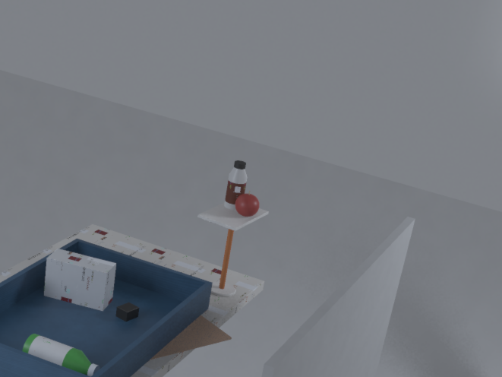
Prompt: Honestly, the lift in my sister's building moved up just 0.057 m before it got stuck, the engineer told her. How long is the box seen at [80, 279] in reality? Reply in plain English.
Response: Somewhere around 0.17 m.

